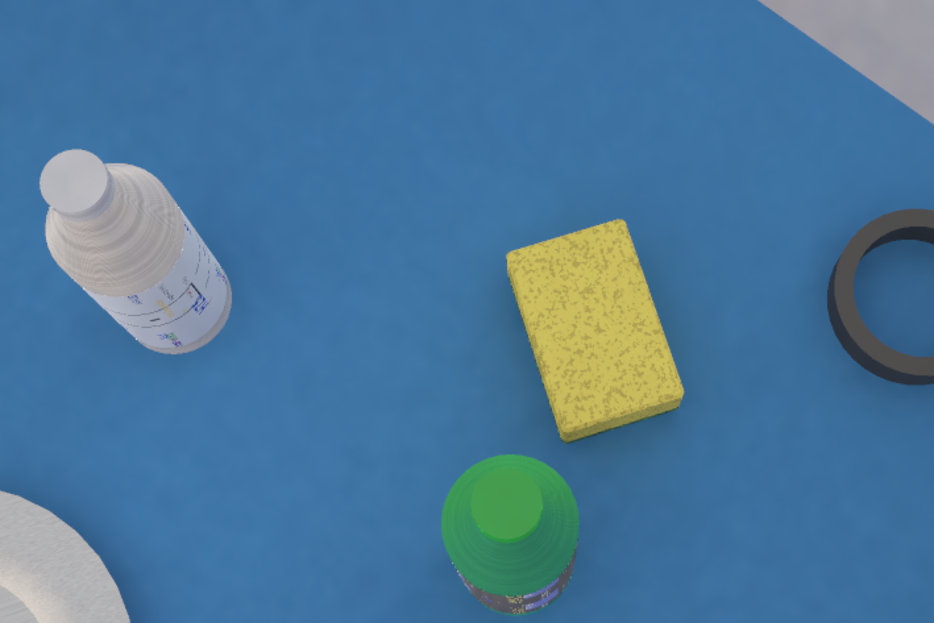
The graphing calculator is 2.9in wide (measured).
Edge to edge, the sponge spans 2.7in.
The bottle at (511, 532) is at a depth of 25in.
